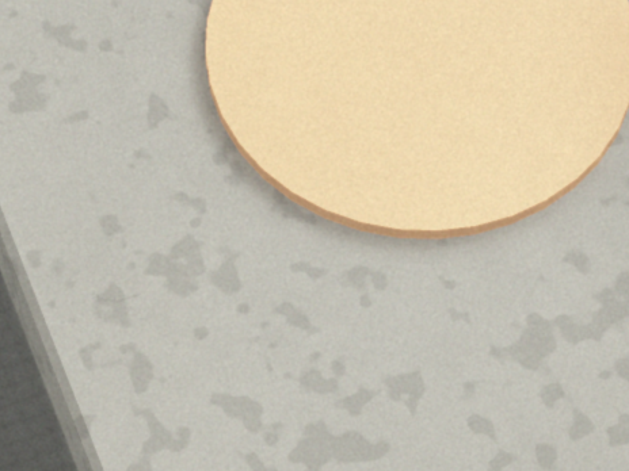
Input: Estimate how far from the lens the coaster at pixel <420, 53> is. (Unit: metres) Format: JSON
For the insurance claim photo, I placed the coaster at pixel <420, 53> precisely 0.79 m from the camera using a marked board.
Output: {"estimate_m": 0.79}
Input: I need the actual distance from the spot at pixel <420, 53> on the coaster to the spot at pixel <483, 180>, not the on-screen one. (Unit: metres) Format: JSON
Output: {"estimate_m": 0.04}
